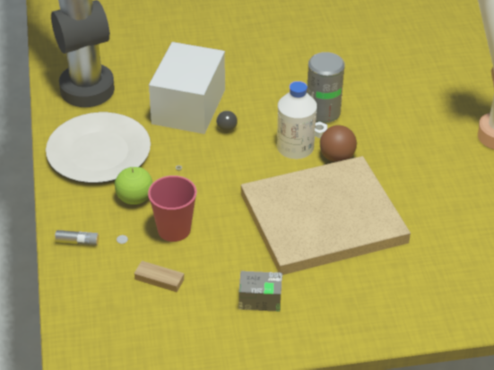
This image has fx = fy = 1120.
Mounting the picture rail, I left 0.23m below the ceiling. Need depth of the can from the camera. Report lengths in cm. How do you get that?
Physical span ≈ 6.3 cm
Edges: (307, 86), (342, 89)
Span in pixels = √((342 - 307)² + (89 - 86)²) = 35 px
Distance from the camera = focal length × physical span / span in pixels = 1120 × 6.3 / 35 = 201.6 cm
